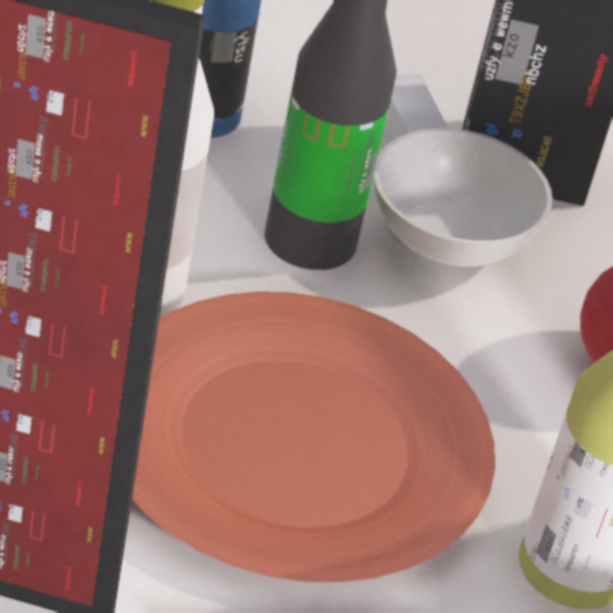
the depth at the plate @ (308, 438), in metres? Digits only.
1.21

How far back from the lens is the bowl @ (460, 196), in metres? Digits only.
1.39

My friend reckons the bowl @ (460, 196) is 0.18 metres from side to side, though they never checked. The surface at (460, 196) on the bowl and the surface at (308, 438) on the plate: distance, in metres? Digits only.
0.25

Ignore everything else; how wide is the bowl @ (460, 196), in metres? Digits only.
0.11

